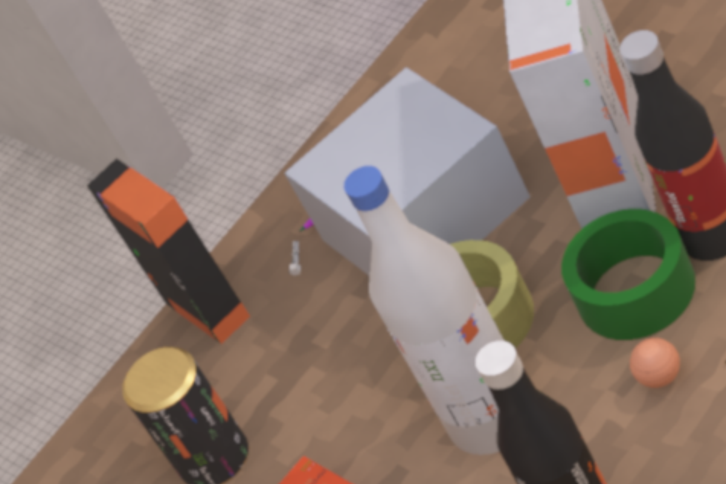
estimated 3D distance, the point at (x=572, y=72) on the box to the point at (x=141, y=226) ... 0.4 m.
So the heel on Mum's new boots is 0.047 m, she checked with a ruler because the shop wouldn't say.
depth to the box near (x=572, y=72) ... 1.95 m.
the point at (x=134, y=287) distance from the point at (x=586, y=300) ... 1.61 m.
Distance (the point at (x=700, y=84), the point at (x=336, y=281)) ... 0.37 m.
